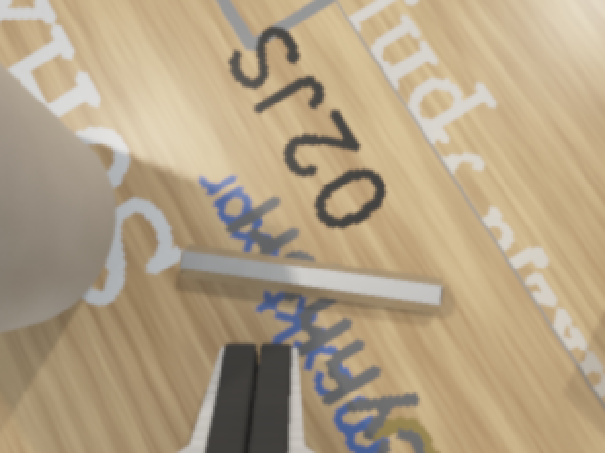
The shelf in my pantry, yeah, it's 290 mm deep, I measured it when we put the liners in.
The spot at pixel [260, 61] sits 164 mm from the camera.
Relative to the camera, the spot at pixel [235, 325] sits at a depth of 154 mm.
